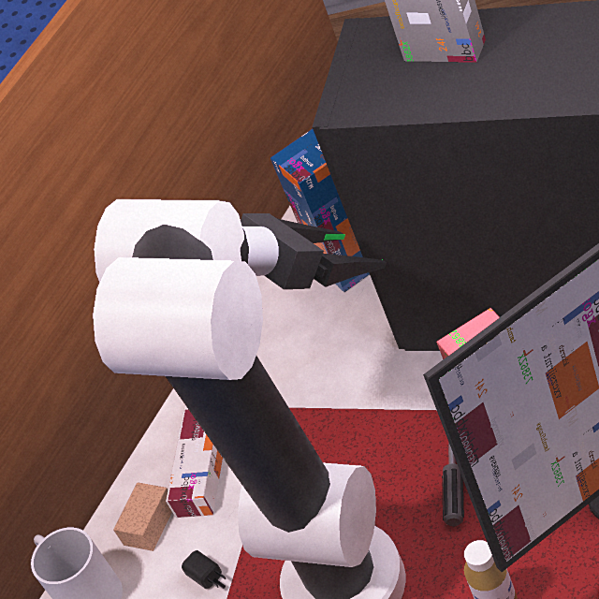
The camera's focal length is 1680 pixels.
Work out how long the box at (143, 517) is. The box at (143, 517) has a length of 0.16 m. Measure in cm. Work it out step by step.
True size = 16.0 cm, as given
So the length is 16.0 cm.
